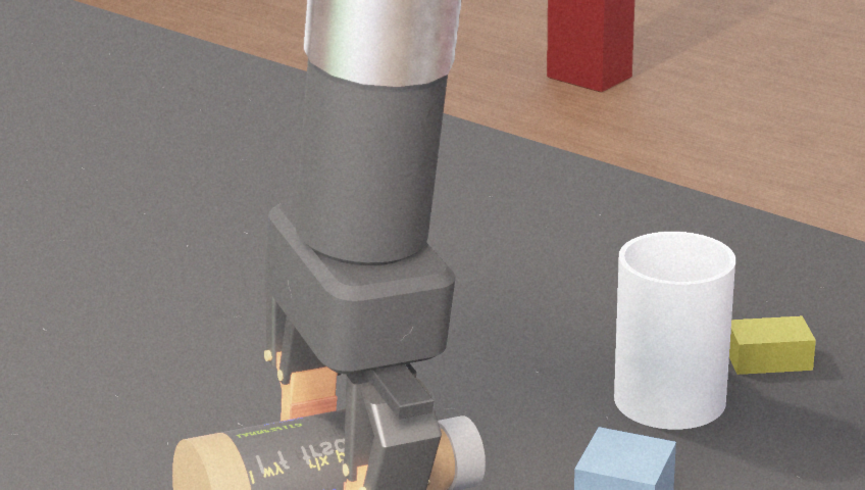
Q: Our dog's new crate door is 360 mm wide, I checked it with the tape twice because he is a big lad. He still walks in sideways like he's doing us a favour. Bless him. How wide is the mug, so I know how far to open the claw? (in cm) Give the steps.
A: Distance: about 98.5 cm
Edge pixels: (616, 326), (729, 334)
Span in pixels = sqrt((729 - 616)^2 + (334 - 326)^2) = 113 px
Focal length: about 1740 px
Physical span = distance * span in pixels / focal length = 98.5 * 113 / 1740 = 6.4 cm
